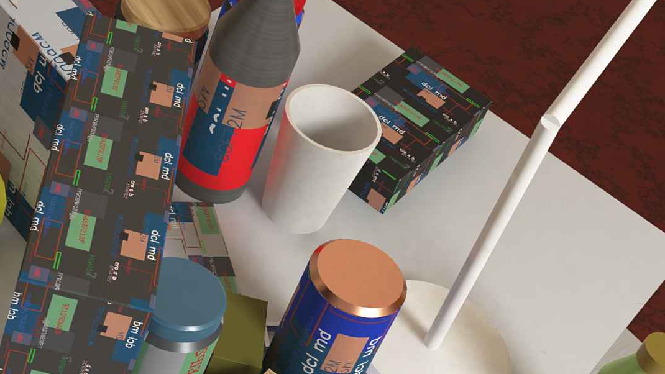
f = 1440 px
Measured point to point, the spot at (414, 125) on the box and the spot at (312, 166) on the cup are 162 mm apart.
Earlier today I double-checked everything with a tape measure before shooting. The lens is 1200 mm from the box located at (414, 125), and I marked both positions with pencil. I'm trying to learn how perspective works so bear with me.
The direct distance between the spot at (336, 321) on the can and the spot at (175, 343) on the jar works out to 105 mm.
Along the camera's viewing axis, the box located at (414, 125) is 1200 mm out.
